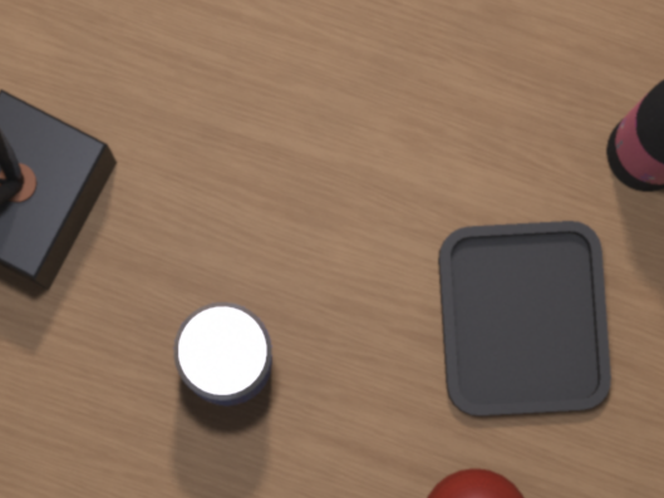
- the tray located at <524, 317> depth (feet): 4.6
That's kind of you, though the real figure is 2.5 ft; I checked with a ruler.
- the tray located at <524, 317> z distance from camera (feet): 2.5
